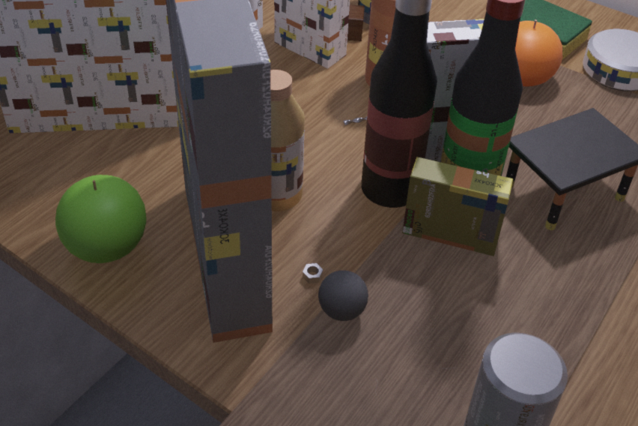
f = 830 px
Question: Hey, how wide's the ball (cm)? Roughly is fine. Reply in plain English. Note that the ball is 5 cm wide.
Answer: The ball measures 5 cm across.

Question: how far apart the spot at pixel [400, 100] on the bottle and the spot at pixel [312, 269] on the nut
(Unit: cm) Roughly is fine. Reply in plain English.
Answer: In the real scene, the spot at pixel [400, 100] on the bottle and the spot at pixel [312, 269] on the nut are separated by 21 cm, point to point.

